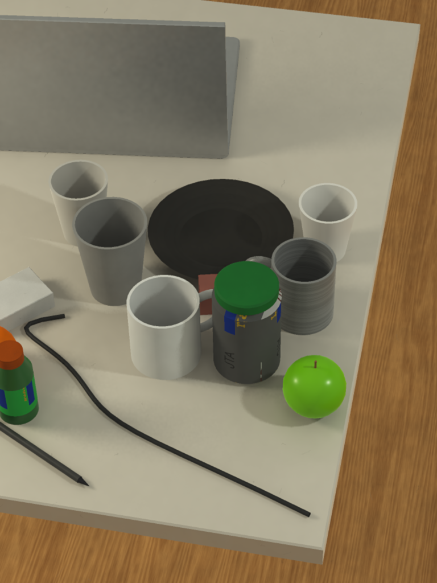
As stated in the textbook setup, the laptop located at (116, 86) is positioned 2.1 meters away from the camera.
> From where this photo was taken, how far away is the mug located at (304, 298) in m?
Depth: 1.92 meters.
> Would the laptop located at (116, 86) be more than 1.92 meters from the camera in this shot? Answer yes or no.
Yes.
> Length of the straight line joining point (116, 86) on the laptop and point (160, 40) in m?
I get 0.11 meters.
